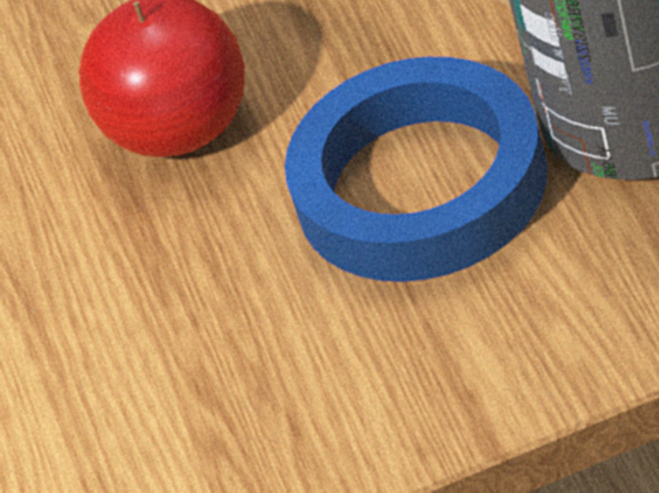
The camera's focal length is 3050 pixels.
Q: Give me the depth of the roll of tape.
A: 1.23 meters
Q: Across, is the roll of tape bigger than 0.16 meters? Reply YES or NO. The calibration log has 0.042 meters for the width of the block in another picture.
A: NO
